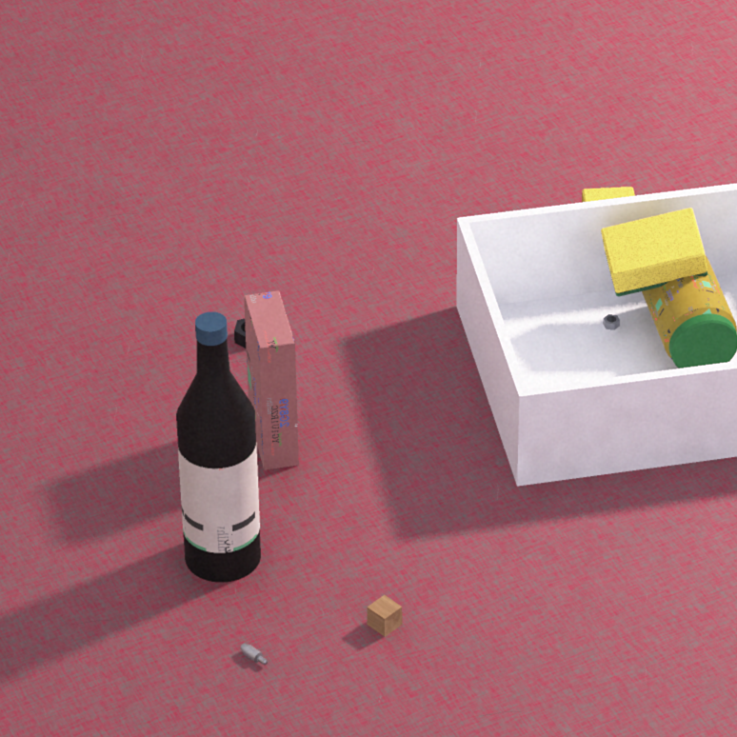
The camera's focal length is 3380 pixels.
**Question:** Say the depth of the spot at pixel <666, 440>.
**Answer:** Maybe 11.3ft.

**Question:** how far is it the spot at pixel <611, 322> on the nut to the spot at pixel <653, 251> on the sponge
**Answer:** That's roughly 0.4ft.

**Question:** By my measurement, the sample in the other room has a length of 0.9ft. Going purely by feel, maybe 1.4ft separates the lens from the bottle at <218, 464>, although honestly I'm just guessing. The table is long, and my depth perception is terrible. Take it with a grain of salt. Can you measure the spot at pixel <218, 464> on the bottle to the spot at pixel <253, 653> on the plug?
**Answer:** My estimate is 0.6ft.

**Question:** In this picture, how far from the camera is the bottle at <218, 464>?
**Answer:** Somewhere near 10.6ft.

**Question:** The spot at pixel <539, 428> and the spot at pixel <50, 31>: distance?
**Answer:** It comes to 3.3ft.

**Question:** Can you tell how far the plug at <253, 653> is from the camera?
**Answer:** 10.7ft, roughly.

